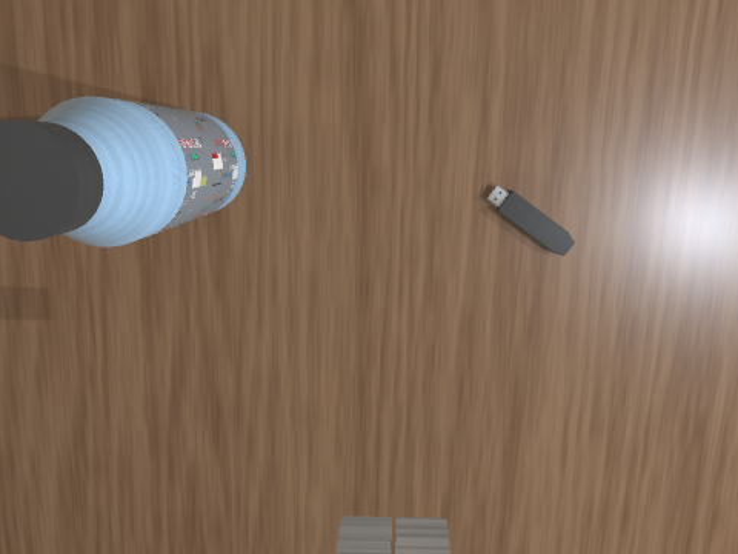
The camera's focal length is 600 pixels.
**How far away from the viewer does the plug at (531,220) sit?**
about 0.276 m

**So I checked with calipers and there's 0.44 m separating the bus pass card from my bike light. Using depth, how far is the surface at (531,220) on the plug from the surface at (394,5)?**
about 0.114 m

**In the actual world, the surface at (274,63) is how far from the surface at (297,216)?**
about 0.069 m

